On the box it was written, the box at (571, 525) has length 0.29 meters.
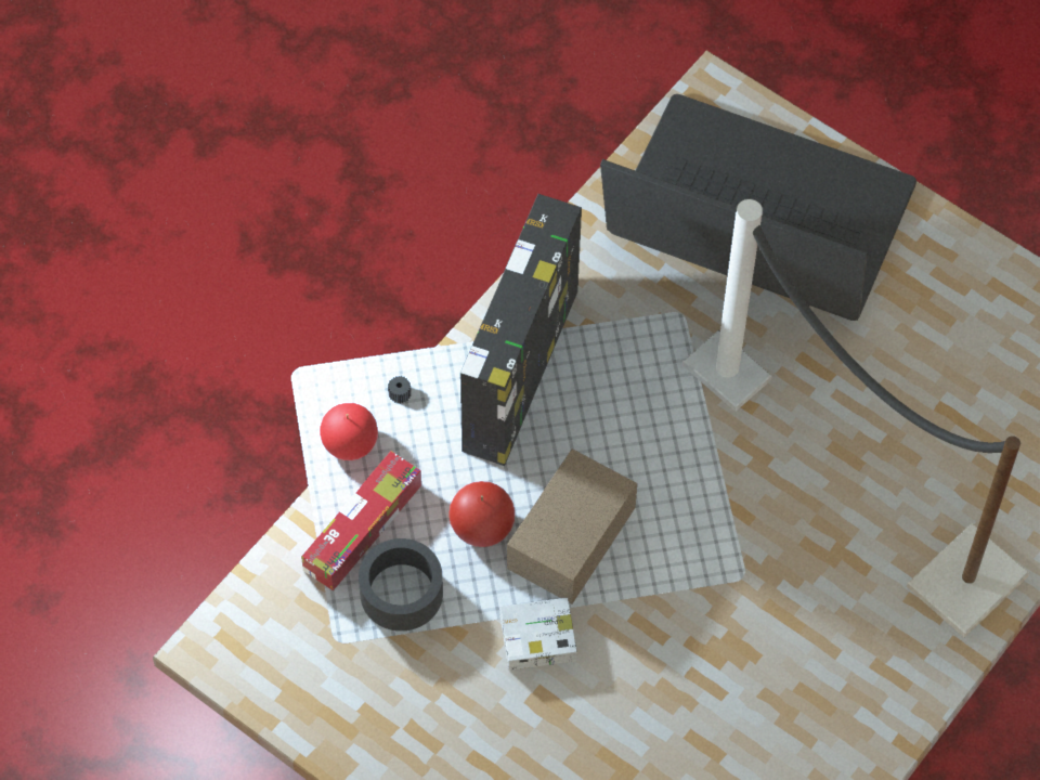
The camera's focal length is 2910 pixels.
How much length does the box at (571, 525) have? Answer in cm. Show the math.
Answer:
Actual size ≈ 29.0 cm, as given
There's nothing to calculate: the length is 29.0 cm.
